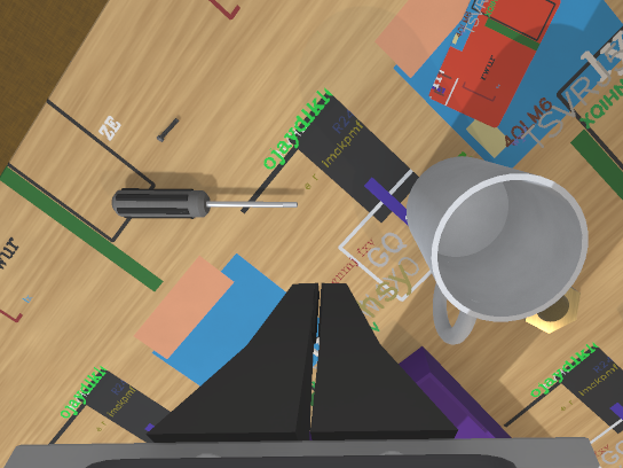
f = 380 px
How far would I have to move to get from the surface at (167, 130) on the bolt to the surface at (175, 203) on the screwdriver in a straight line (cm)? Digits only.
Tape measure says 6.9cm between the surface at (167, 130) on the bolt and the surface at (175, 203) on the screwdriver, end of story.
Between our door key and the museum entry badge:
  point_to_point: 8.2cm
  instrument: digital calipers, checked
6.9

